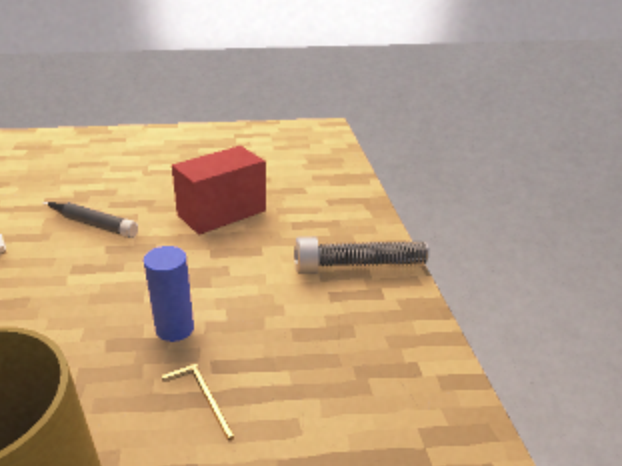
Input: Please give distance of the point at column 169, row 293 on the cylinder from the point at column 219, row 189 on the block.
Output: Just about 15.4 cm.
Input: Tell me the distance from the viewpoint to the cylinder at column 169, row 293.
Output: It's 34.5 cm away.
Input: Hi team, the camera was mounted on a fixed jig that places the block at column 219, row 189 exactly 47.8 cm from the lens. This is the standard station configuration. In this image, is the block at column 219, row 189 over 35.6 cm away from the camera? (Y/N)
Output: Y
